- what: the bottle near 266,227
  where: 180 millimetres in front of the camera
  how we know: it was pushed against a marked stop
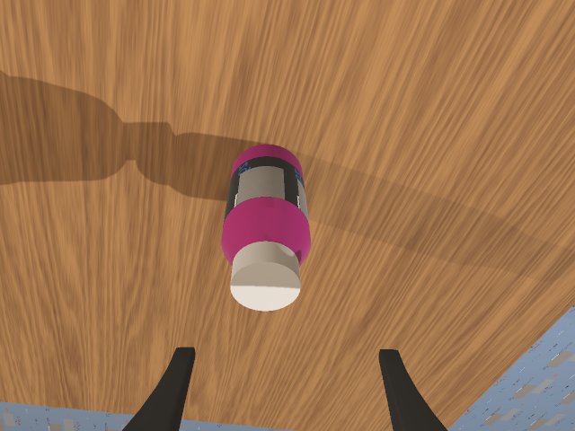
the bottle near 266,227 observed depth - 180 millimetres
